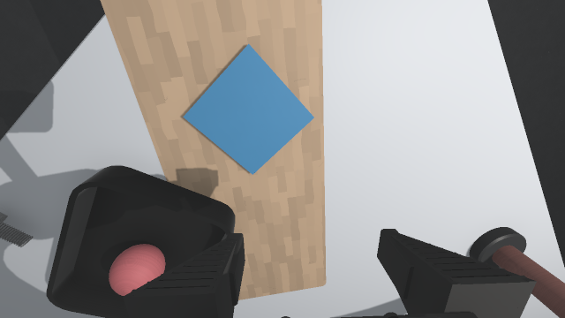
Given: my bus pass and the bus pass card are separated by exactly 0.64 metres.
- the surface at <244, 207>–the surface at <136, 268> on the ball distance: 0.15 metres
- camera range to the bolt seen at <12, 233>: 0.27 metres
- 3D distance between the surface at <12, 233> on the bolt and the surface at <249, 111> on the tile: 0.34 metres
